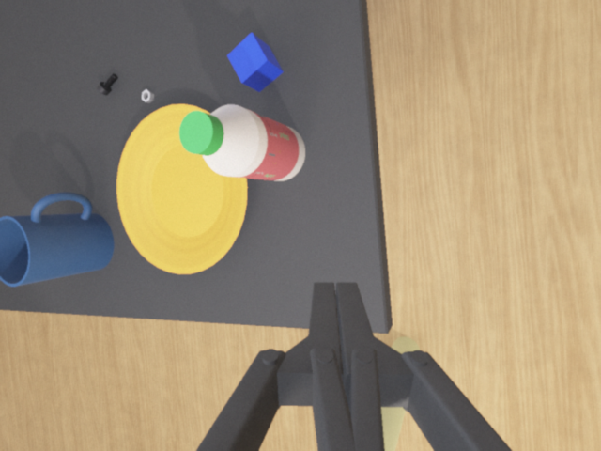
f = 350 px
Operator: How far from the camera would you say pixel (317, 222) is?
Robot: Approx. 35.2 centimetres
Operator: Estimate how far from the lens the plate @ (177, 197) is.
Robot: Approx. 42 centimetres
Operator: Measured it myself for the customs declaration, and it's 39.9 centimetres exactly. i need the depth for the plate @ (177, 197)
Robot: 39.9 centimetres
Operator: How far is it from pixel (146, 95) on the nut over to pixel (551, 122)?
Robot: Approx. 99.4 centimetres
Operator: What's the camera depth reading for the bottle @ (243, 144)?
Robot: Approx. 25.2 centimetres
